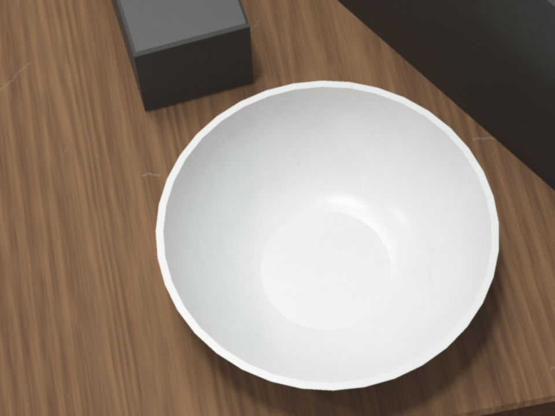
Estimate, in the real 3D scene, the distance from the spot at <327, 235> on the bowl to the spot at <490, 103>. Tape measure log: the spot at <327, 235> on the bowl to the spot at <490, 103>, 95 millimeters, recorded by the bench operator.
95 millimeters.
